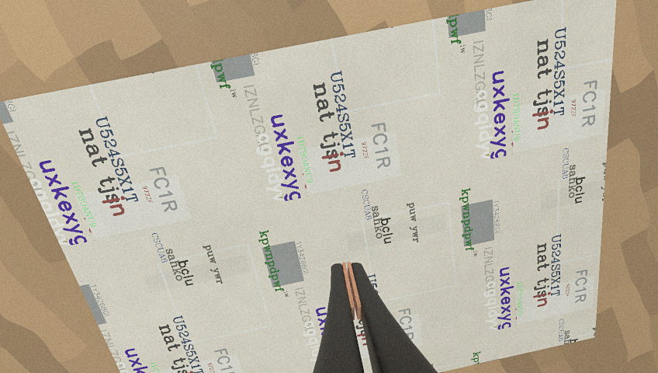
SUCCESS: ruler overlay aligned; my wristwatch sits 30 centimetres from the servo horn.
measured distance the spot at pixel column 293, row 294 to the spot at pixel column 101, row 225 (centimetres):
11
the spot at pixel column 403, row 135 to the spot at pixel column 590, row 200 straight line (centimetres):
12
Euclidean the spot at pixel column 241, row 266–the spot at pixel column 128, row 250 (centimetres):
6
